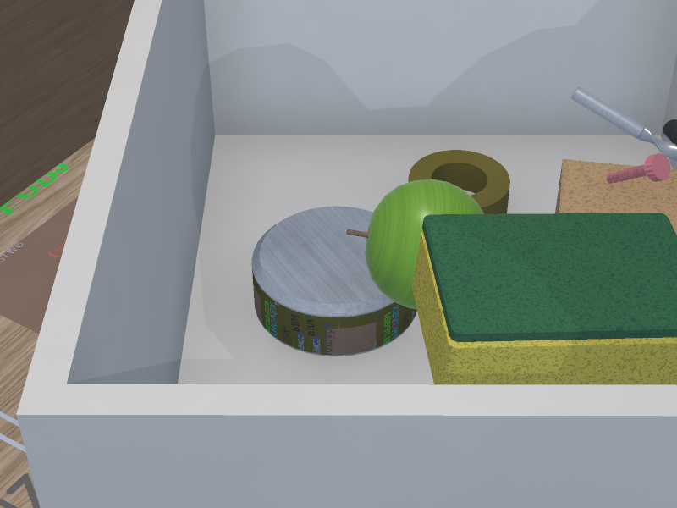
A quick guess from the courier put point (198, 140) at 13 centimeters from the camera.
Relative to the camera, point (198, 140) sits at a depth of 67 centimeters.
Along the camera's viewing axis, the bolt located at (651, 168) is 52 centimeters out.
